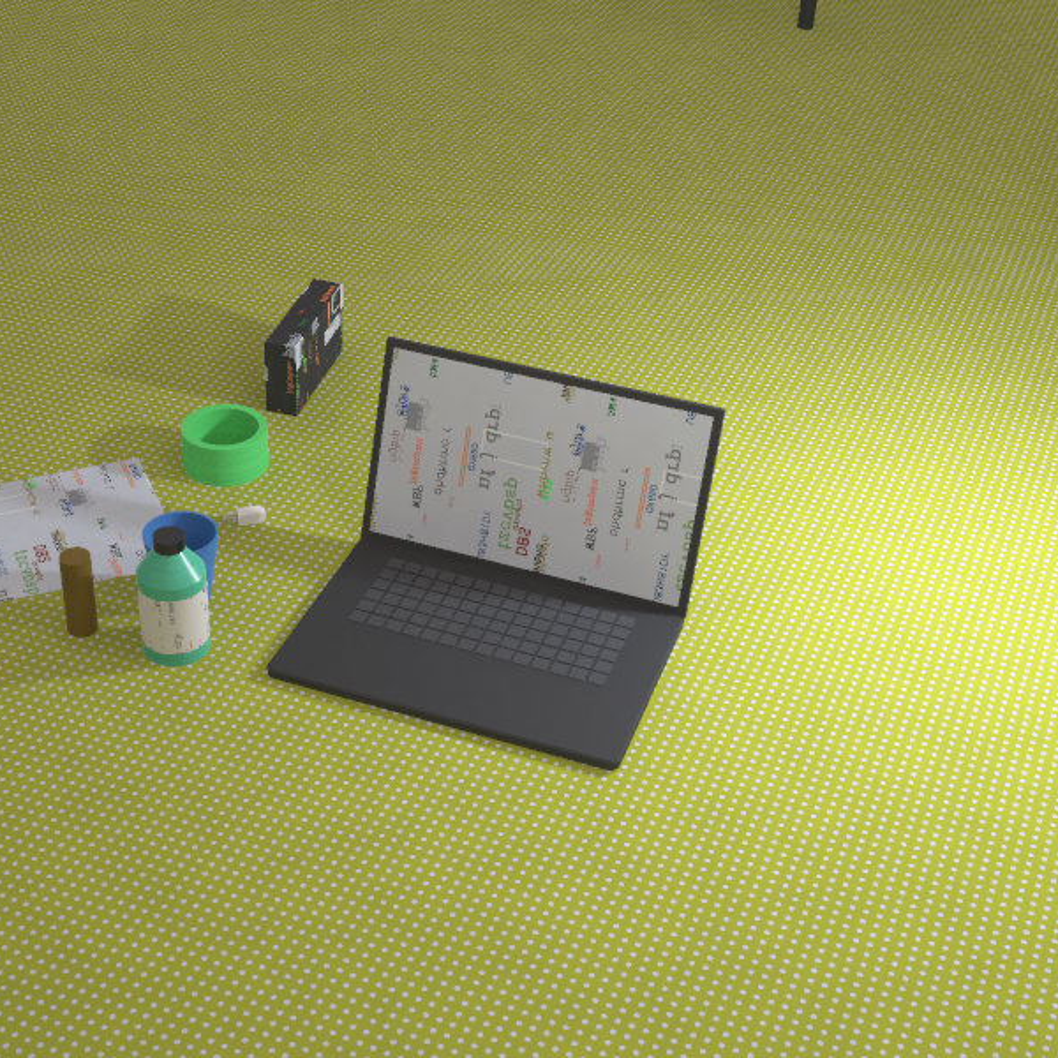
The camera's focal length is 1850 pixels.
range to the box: 2.13 metres
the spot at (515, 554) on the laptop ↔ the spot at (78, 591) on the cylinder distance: 0.44 metres
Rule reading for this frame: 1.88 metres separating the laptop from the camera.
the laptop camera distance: 1.88 metres
